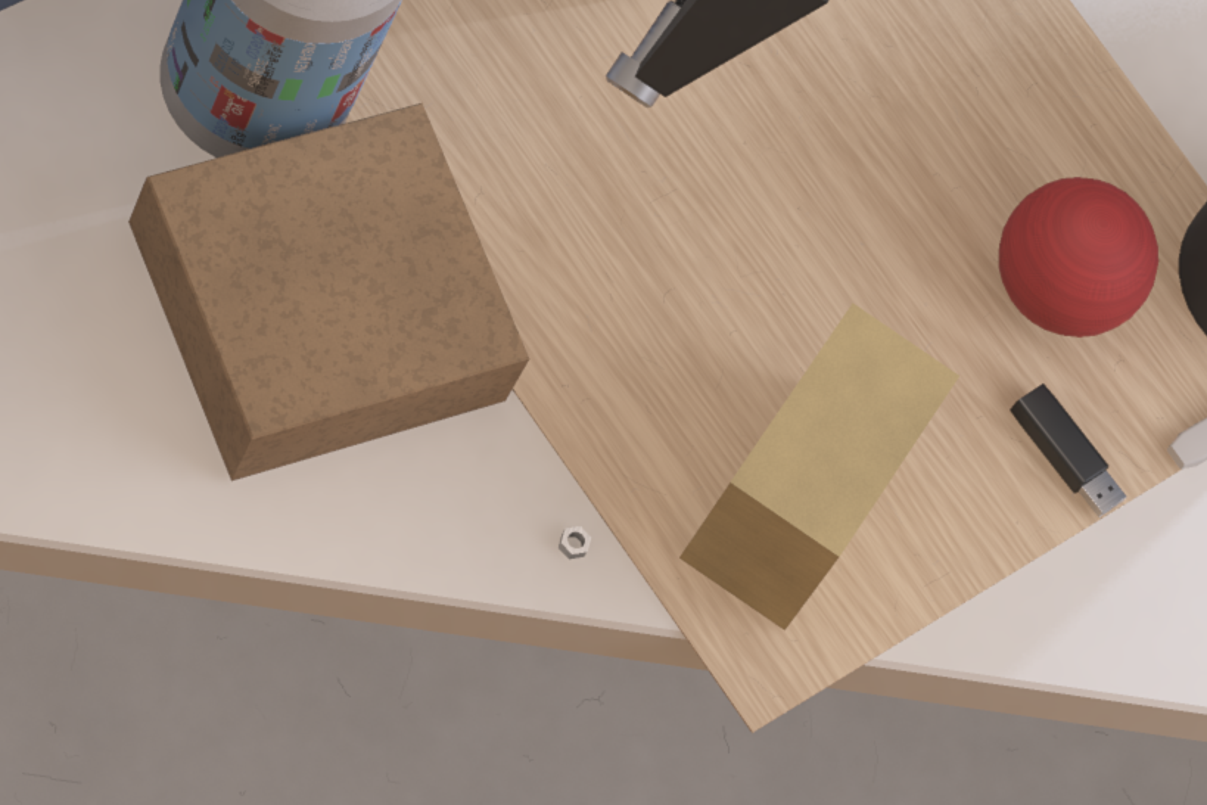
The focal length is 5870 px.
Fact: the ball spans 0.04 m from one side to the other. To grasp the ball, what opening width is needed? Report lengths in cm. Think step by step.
Actual size ≈ 4.0 cm (as stated)
So the width is 4.0 cm.
